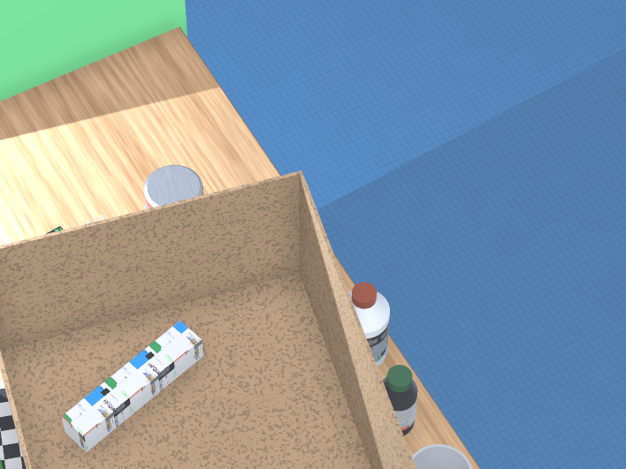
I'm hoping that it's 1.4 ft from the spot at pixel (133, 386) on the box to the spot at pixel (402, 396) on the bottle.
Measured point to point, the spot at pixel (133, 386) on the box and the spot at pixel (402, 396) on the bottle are 1.1 ft apart.
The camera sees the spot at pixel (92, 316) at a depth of 8.1 ft.
